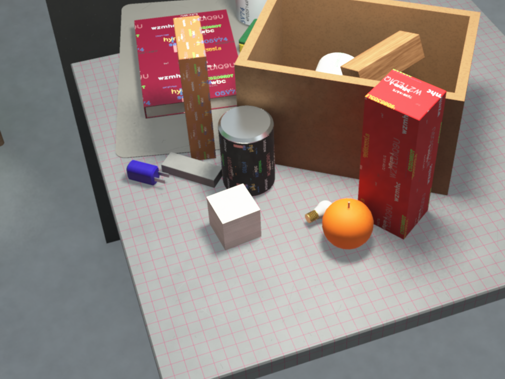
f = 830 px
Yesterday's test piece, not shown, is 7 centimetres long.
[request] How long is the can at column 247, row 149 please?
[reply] 11.5 centimetres.
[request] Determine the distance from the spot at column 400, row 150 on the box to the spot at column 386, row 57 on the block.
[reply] 18.6 centimetres.
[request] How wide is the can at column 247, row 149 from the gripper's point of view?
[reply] 7.2 centimetres.
